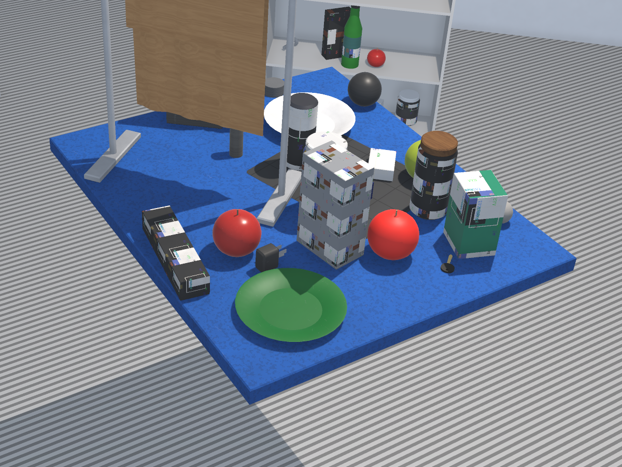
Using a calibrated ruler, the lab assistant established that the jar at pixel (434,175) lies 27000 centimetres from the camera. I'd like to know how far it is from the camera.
About 171 centimetres, going by the photo. Is 27000 centimetres a typo?
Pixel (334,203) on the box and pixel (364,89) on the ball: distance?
Approx. 49 centimetres
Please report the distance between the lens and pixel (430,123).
Approx. 376 centimetres
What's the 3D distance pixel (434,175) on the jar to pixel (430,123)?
Approx. 208 centimetres
